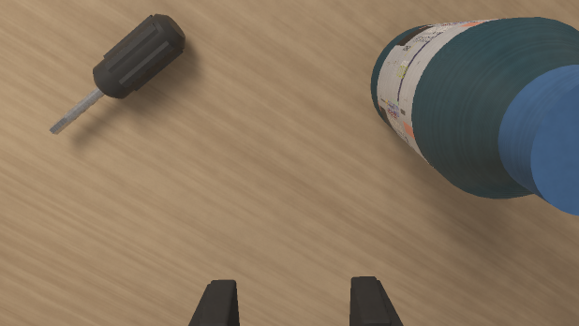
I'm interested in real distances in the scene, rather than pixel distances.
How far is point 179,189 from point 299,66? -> approx 86 mm
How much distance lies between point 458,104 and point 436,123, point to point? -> Somewhere around 8 mm.
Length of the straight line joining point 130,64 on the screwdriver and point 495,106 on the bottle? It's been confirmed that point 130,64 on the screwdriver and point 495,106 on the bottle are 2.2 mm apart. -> About 137 mm, going by the photo. Is 2.2 mm a typo?
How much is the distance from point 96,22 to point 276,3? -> The distance is about 81 mm.
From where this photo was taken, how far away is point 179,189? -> Close to 200 mm.
